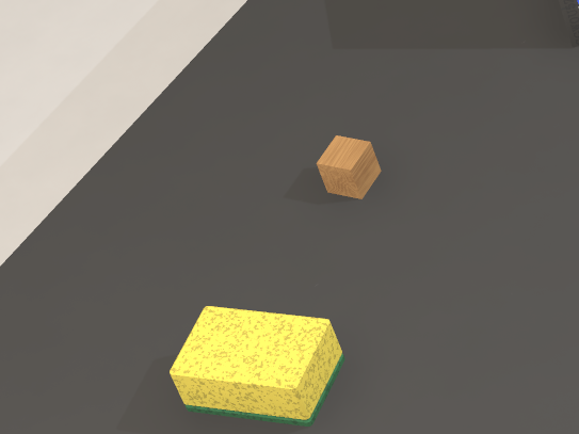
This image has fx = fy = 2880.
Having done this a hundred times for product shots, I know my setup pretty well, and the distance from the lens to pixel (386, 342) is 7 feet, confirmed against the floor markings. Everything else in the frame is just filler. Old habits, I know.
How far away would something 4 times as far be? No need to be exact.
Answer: 28 feet.
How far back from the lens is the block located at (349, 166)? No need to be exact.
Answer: 7 feet.
